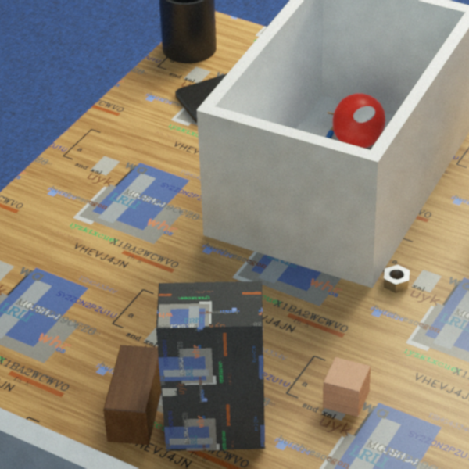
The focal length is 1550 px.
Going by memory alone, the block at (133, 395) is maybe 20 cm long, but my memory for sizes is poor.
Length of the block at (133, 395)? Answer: It's 10 cm long.
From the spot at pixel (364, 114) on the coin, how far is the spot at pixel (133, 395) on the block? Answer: Roughly 47 cm in a straight line.
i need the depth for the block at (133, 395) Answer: The camera is 145 cm from the block at (133, 395).
